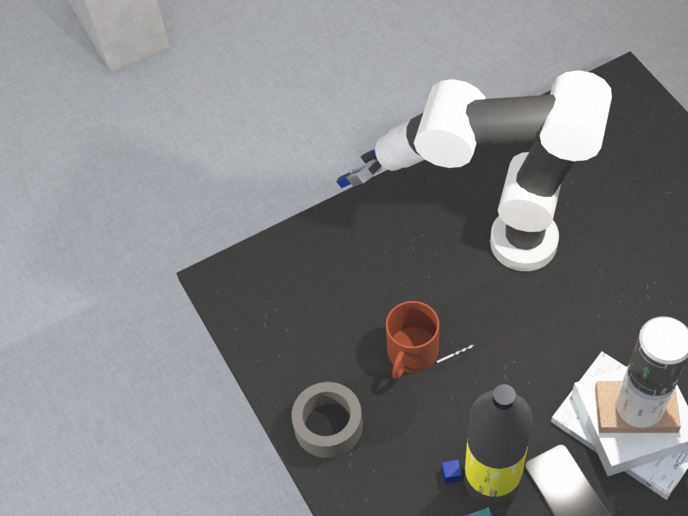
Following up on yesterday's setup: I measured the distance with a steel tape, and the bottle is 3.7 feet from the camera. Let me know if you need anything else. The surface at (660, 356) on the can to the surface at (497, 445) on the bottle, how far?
Approximately 0.6 feet.
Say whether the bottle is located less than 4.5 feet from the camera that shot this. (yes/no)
Yes.
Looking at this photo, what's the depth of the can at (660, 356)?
Approximately 3.7 feet.
